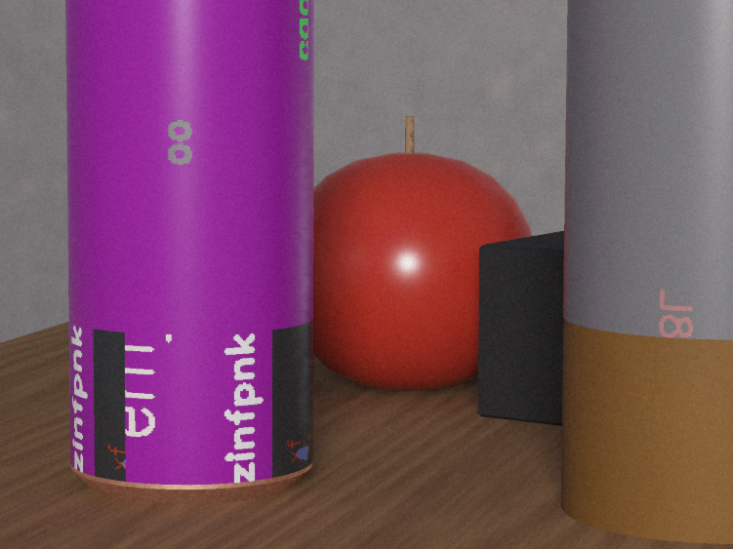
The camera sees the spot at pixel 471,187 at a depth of 57.4cm.
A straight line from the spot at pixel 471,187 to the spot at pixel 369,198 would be 2.8cm long.
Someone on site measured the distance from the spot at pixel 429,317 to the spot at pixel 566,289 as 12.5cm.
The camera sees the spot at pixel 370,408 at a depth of 57.5cm.
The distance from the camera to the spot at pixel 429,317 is 57cm.
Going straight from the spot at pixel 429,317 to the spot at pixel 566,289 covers 12.5cm.
